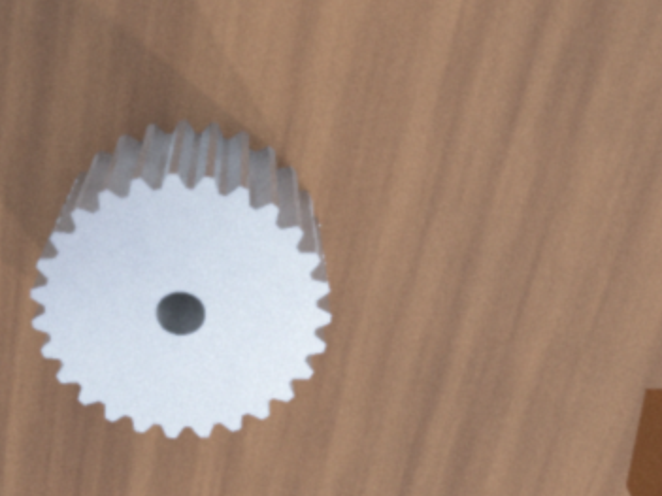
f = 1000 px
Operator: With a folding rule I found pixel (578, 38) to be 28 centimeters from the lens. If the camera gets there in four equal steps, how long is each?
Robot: 7 centimeters
